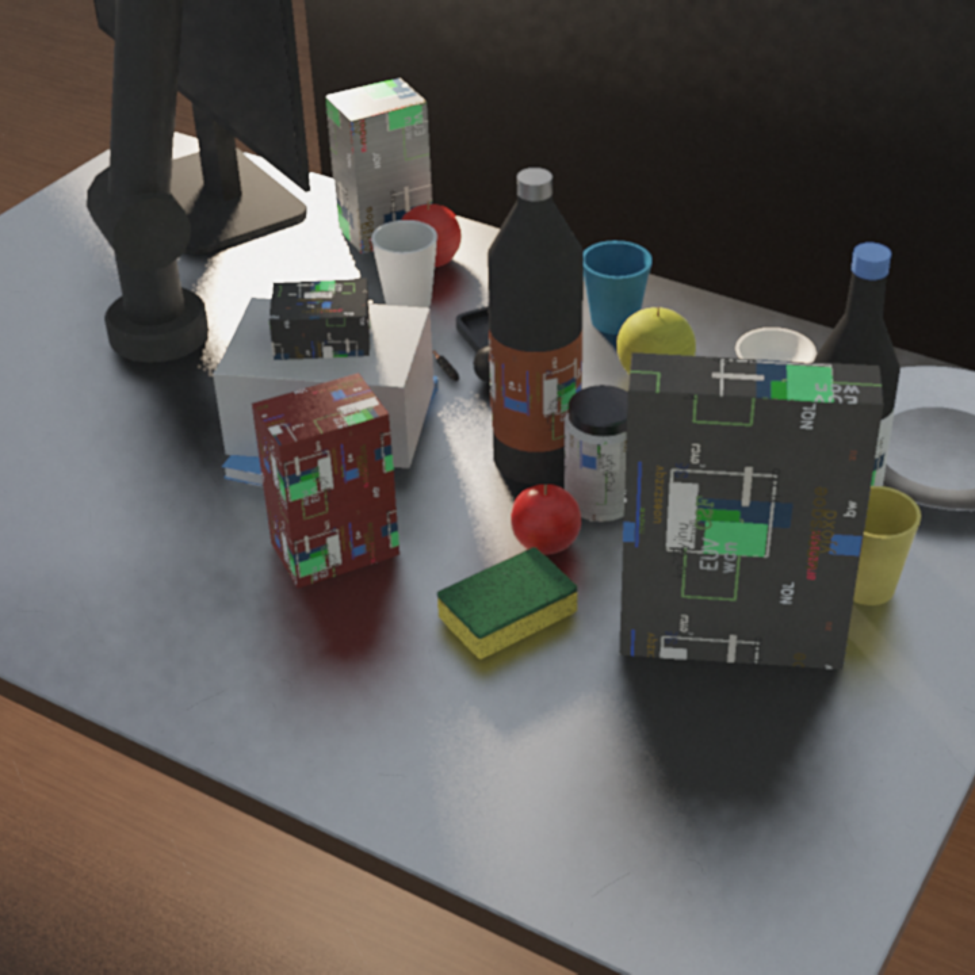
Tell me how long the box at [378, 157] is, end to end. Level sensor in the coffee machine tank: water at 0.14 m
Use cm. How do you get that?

Distance from the camera ~ 191.7 cm
Endpoints: (374, 85), (387, 223)
Span in pixels = sqrt((387 - 374)**2 + (223 - 85)**2) = 139 px
Focal length ~ 1670 px
True span = distance from the camera * span in pixels / focal length = 191.7 * 139 / 1670 = 16.0 cm
